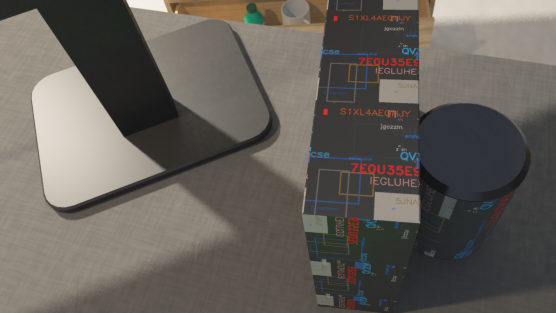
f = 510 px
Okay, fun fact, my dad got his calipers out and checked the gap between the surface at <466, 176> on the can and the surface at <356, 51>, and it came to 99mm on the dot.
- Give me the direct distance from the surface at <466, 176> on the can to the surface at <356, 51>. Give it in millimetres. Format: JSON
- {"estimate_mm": 99}
